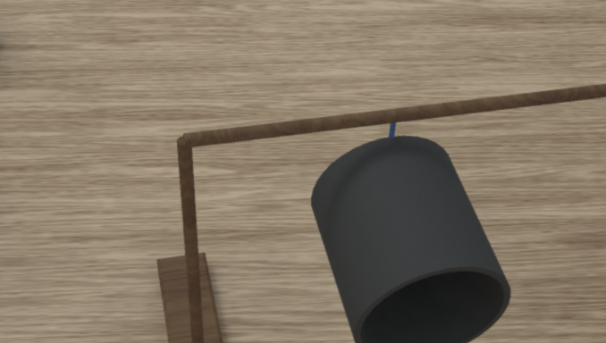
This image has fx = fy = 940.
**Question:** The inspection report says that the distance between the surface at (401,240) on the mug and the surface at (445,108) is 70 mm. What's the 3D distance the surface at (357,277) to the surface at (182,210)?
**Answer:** 90 mm

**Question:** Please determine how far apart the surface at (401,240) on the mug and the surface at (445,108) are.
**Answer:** 70 mm

